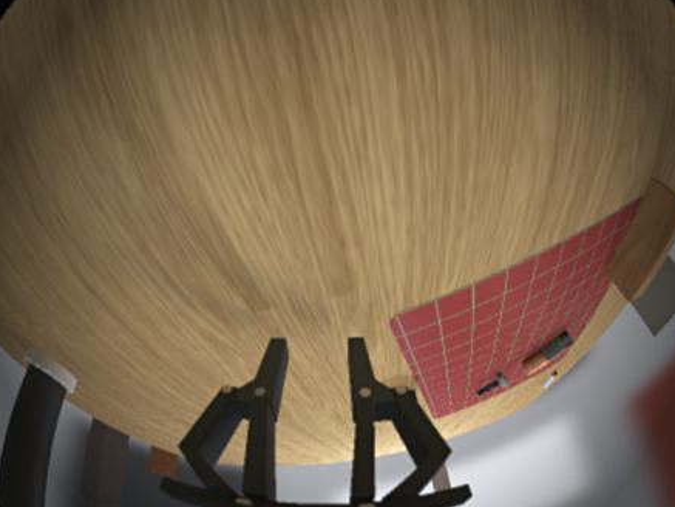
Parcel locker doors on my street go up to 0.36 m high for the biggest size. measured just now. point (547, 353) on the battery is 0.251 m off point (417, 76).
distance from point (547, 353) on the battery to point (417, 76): 0.251 m.
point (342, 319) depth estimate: 0.113 m.
